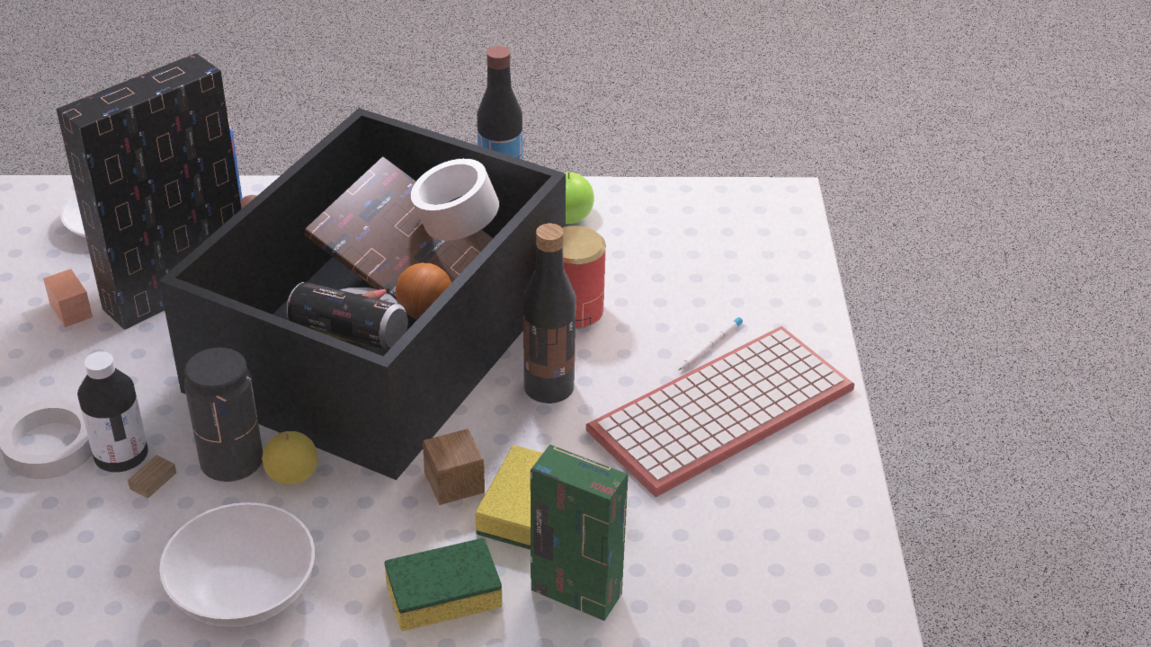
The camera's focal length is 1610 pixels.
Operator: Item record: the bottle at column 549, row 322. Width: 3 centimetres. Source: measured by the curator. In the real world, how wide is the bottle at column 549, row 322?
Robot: 3 centimetres.
